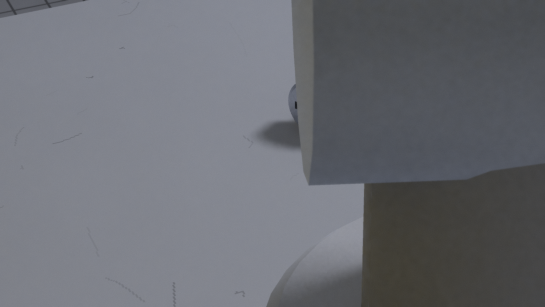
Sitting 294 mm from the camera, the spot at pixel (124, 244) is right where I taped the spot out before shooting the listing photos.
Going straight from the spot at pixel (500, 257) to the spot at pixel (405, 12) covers 50 mm.
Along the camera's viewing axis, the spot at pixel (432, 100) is 160 mm out.
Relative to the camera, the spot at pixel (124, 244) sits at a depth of 294 mm.
